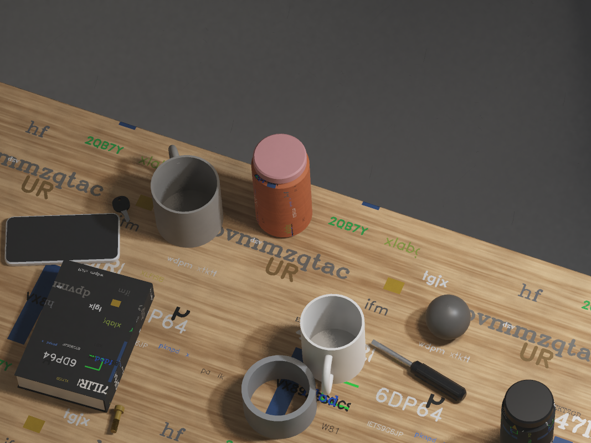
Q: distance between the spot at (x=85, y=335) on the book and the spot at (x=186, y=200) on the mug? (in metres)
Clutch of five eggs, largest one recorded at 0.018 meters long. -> 0.25 meters
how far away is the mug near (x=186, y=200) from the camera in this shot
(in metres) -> 3.72 meters
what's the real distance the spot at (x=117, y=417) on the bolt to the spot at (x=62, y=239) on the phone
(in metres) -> 0.27 meters
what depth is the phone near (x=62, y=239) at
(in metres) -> 3.69 meters
